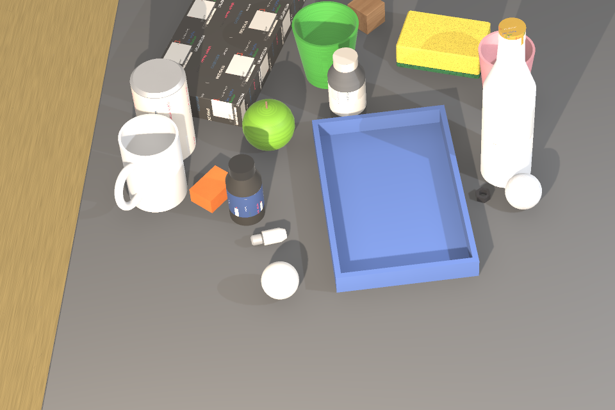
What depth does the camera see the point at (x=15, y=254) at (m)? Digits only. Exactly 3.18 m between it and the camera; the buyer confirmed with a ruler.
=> 3.18
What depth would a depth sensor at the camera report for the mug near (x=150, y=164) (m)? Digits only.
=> 1.95
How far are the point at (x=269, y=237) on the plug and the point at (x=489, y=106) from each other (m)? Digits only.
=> 0.29
